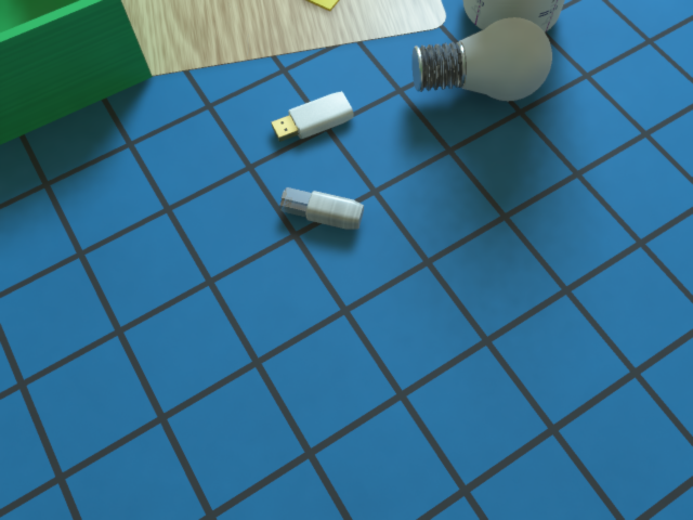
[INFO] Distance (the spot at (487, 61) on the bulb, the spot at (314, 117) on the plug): 10 centimetres
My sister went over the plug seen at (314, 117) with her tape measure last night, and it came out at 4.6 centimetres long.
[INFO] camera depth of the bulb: 35.6 centimetres
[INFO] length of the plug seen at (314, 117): 4.6 centimetres
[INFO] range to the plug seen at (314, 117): 37.3 centimetres
